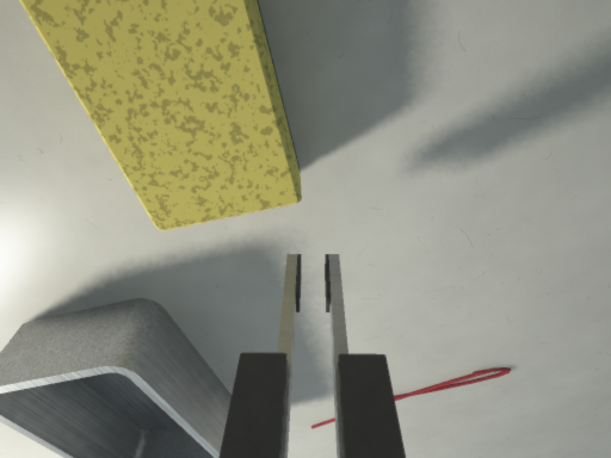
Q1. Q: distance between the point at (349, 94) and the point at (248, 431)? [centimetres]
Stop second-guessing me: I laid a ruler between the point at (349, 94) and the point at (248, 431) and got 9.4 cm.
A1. 9.4 centimeters

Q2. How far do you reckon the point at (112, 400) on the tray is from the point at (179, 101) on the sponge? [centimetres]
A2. 20 centimeters

